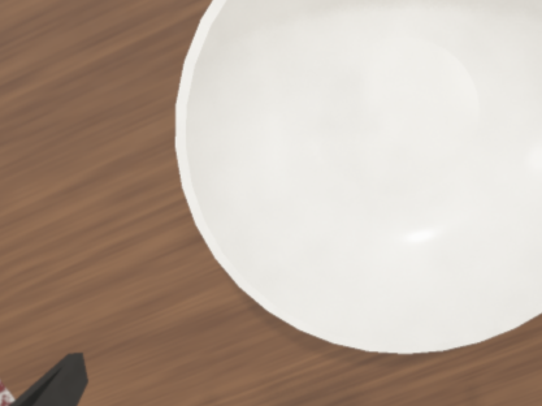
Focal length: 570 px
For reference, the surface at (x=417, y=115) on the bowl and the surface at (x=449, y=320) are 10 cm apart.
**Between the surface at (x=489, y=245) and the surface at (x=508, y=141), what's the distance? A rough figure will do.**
~5 cm.

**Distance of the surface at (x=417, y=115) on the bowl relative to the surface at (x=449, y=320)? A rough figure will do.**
10 cm.

